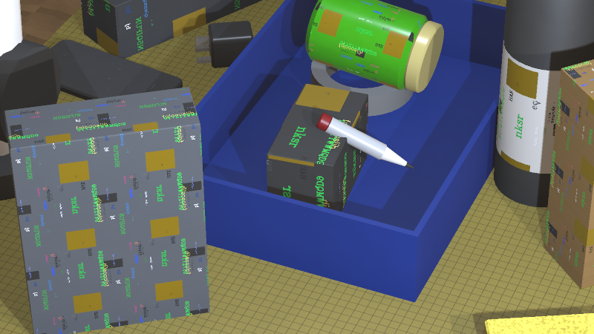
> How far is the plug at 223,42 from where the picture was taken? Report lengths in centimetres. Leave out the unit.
187
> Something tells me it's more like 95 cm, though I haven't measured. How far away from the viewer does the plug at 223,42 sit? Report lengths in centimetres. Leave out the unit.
187
